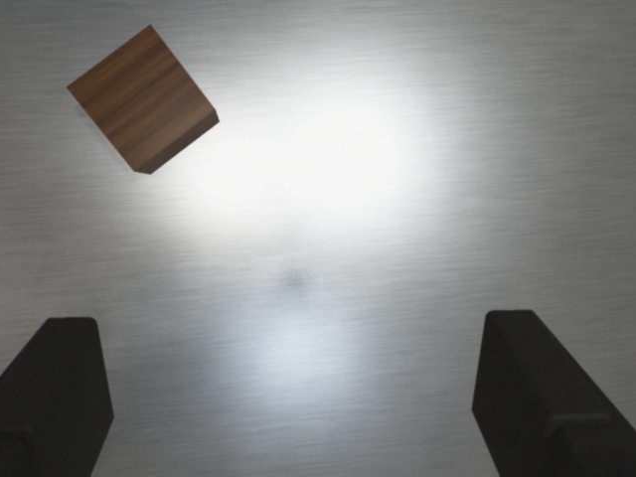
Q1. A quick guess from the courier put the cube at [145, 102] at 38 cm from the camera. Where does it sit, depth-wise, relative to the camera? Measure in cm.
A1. 20 cm

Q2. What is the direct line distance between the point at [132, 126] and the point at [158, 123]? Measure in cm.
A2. 1 cm

